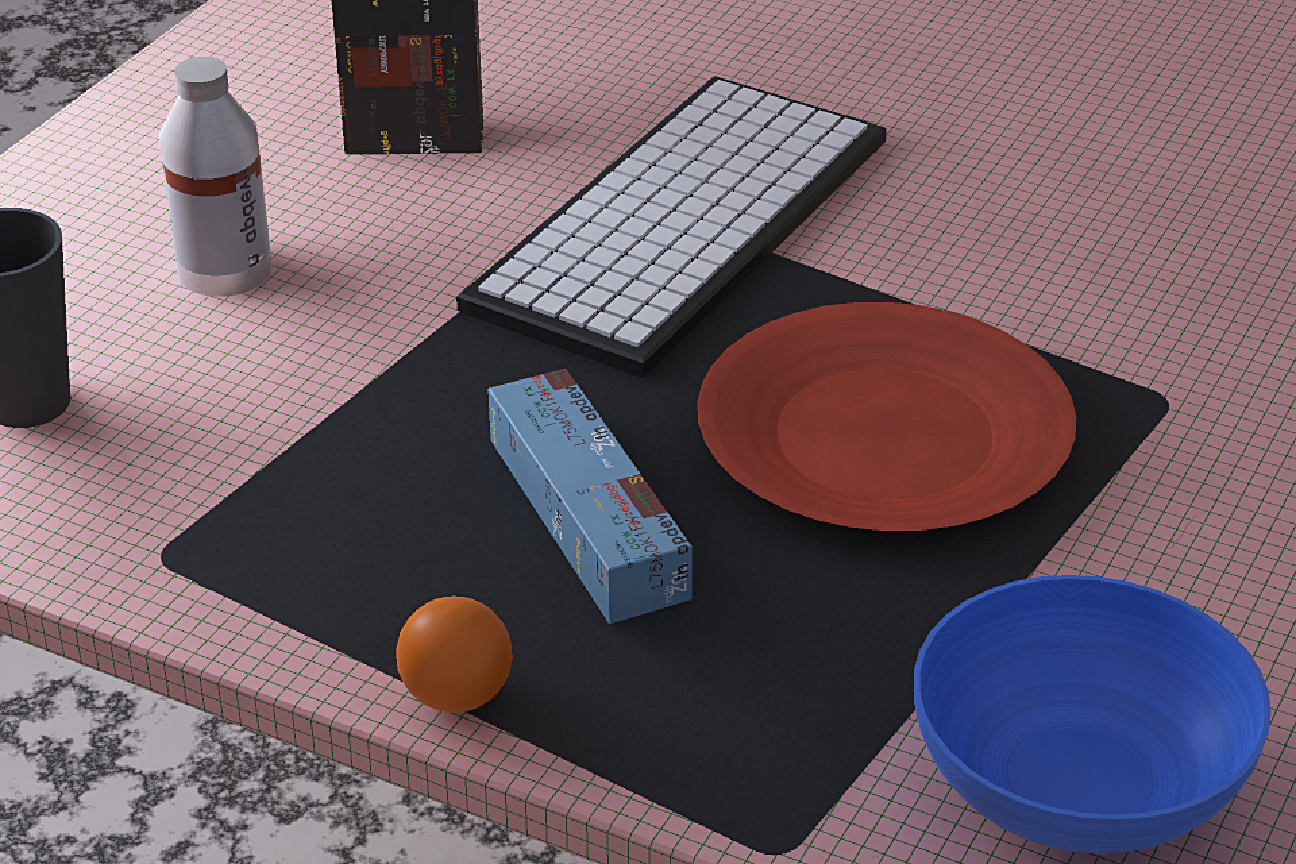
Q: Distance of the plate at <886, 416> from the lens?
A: Roughly 1.5 m.
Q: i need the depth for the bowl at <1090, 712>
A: Roughly 1.3 m.
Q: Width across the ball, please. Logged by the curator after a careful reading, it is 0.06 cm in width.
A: About 0.06 m, going by the photo. Is 0.06 cm a typo?
